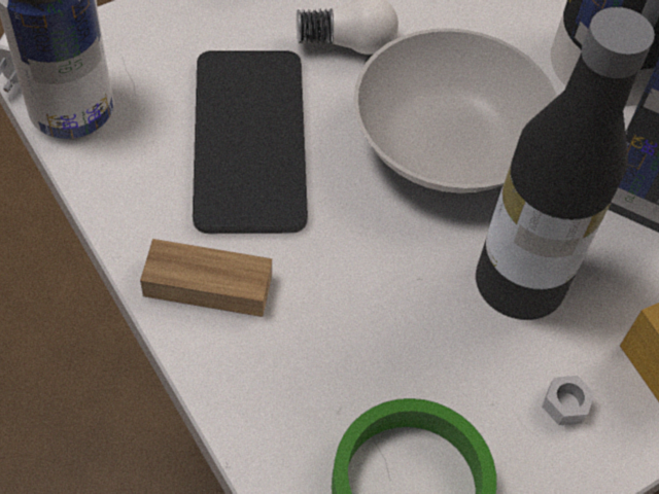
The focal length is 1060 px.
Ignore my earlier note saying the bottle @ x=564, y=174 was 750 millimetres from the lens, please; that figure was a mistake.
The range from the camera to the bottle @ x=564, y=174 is 563 millimetres.
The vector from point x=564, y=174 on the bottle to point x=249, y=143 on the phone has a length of 254 millimetres.
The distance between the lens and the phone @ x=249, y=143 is 739 millimetres.
